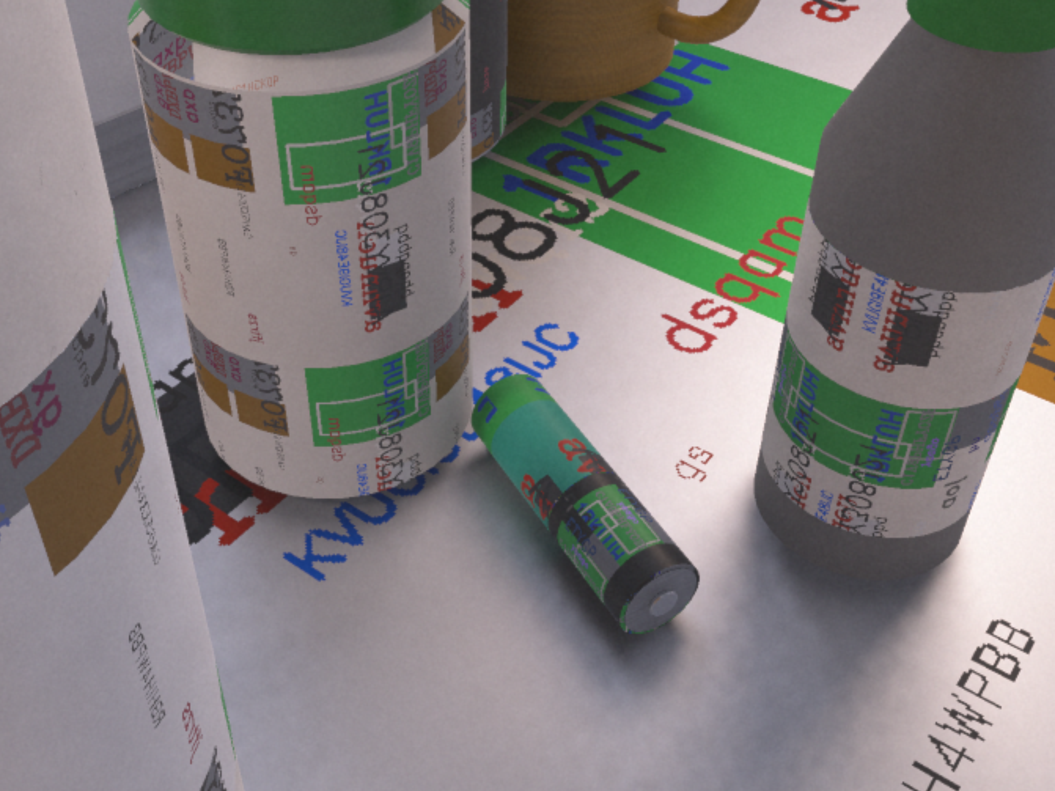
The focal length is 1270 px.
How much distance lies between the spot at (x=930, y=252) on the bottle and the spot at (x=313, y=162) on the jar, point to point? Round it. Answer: 12 cm.
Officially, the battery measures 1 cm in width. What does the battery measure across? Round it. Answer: 1 cm.
